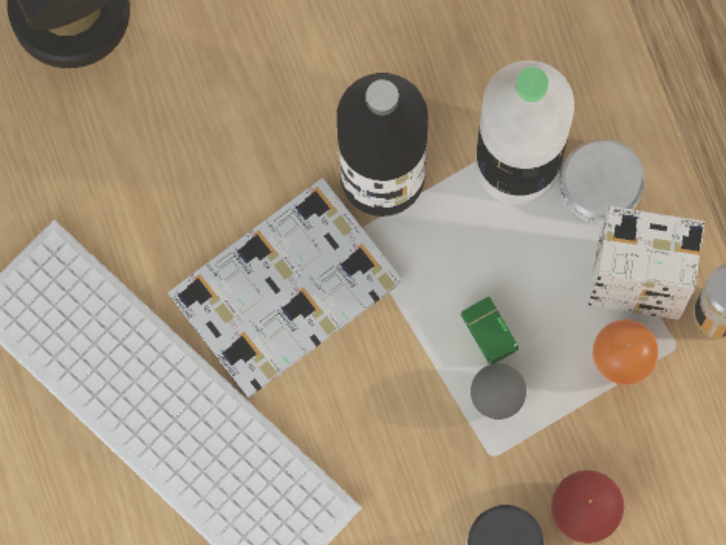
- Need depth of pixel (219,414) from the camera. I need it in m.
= 2.95
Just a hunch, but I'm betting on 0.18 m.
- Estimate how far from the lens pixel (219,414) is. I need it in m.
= 2.95
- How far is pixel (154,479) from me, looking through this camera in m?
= 2.94
